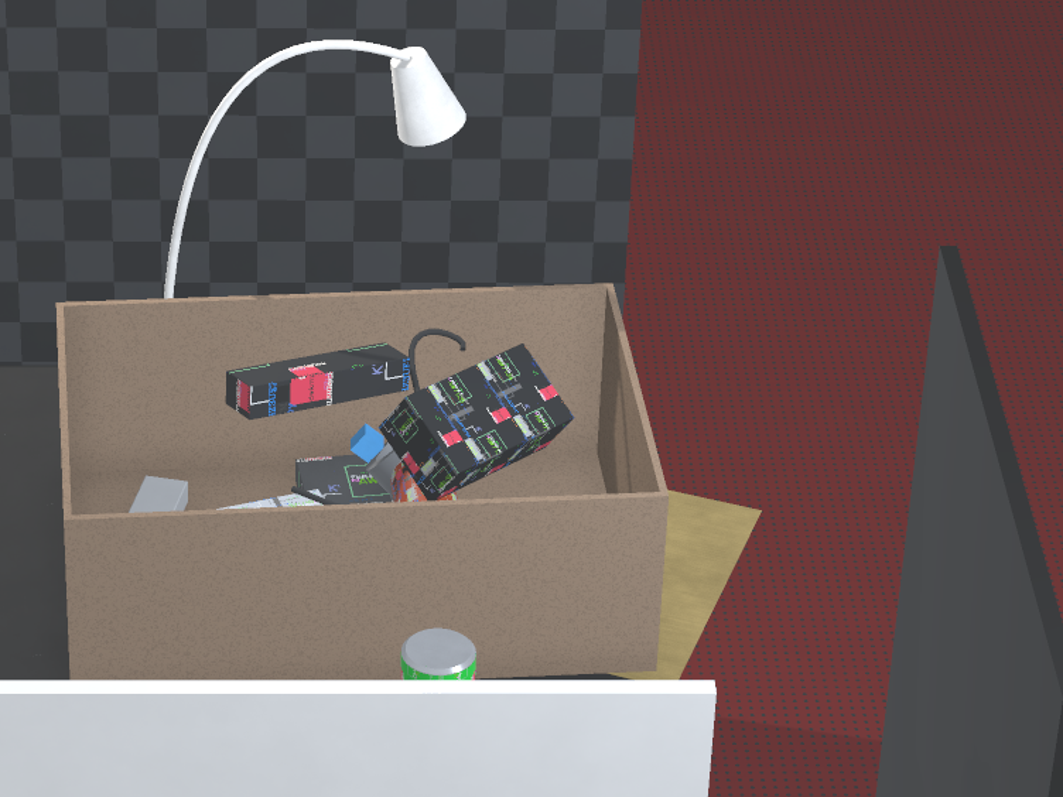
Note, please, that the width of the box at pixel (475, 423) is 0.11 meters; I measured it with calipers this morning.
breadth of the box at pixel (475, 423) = 0.11 meters
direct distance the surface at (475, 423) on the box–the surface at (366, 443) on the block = 0.24 meters
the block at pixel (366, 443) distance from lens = 4.21 meters
